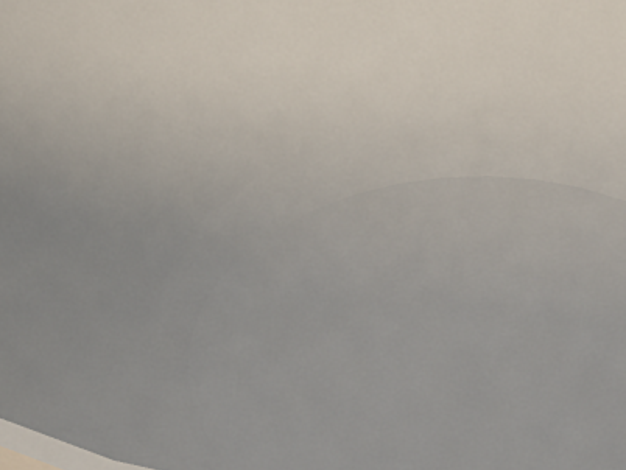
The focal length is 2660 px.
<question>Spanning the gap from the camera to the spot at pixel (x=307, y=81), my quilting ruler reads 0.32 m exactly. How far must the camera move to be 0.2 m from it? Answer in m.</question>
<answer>0.12 m</answer>
